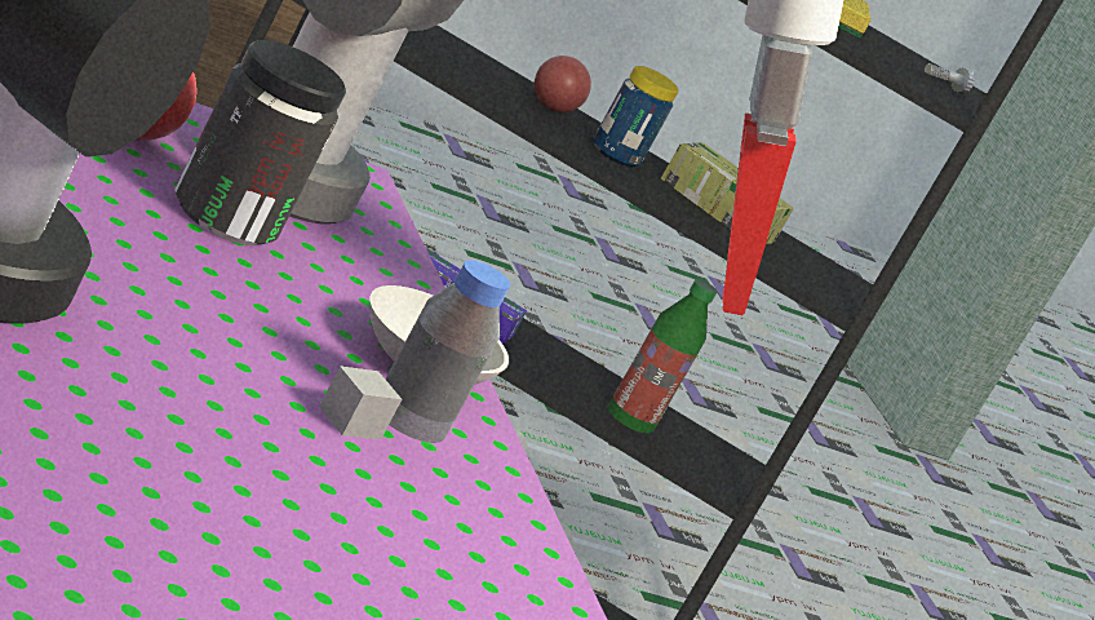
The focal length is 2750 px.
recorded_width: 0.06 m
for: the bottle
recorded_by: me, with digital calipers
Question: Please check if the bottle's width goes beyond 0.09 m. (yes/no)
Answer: no

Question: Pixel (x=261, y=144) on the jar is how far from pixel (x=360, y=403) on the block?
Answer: about 0.28 m

